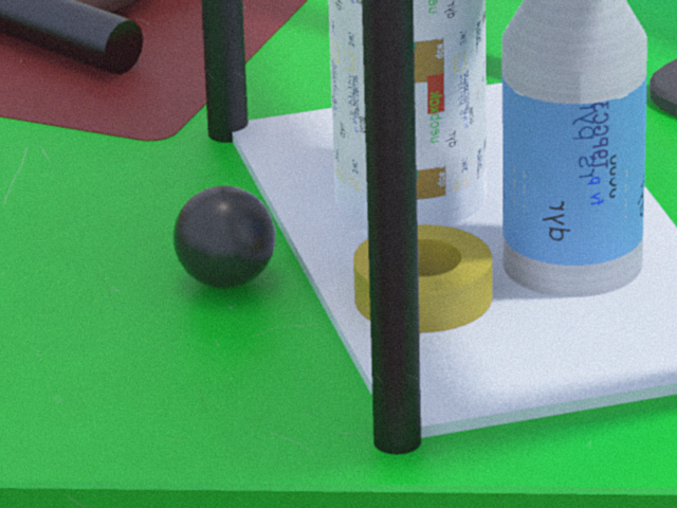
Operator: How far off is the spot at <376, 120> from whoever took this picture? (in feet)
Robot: That's 4 feet.
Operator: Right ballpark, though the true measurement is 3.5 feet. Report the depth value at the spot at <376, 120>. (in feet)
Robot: According to the information above, 3.5 feet.
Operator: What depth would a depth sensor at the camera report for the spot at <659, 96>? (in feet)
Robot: The depth is 4.4 feet.
